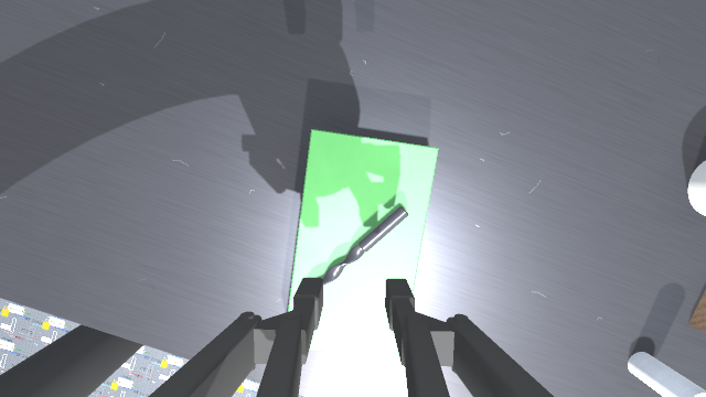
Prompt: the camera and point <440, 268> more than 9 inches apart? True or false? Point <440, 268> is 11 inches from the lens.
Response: True

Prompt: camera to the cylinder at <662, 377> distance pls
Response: 10 inches

